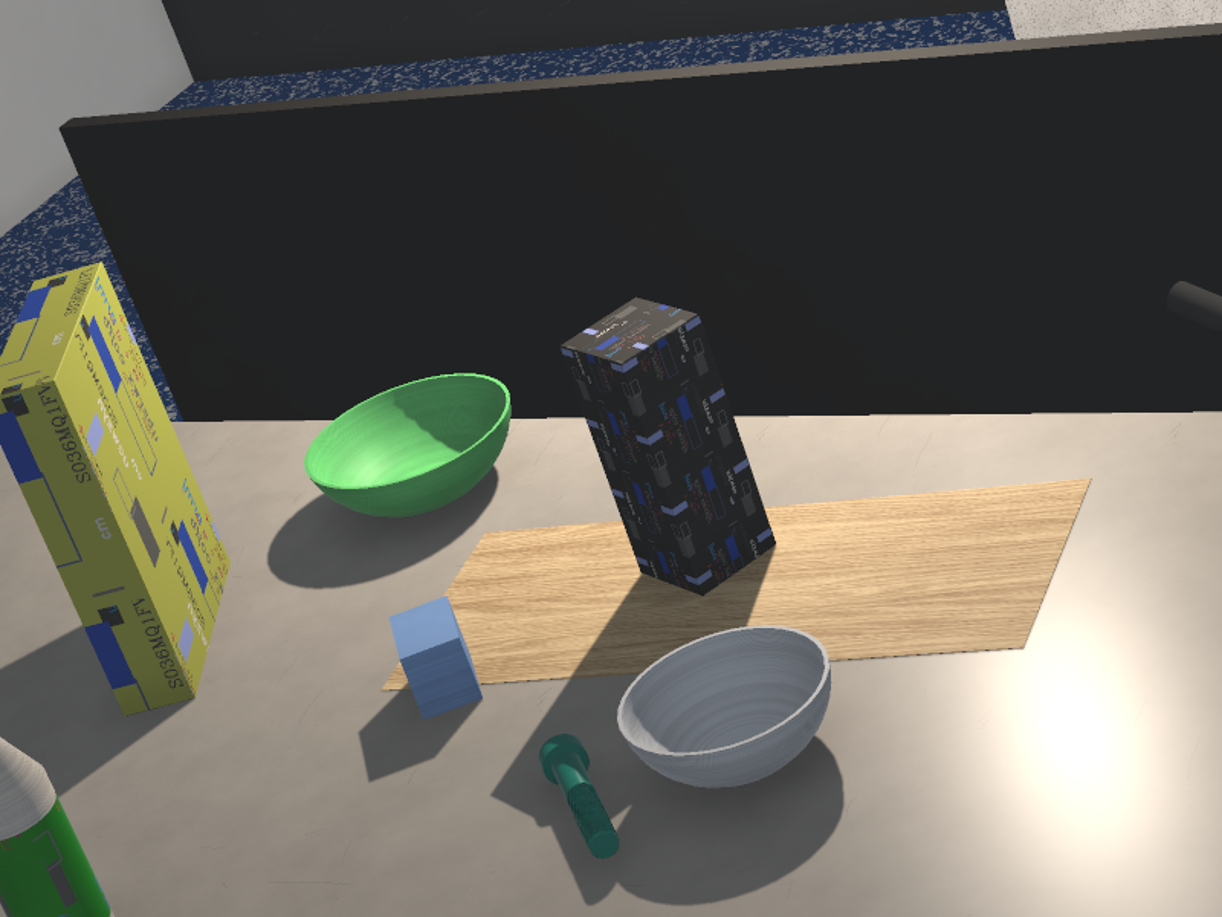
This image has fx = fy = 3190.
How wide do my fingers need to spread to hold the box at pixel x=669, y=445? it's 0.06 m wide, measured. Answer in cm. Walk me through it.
Physical size ≈ 6.0 cm (from the question)
So the width is 6.0 cm.
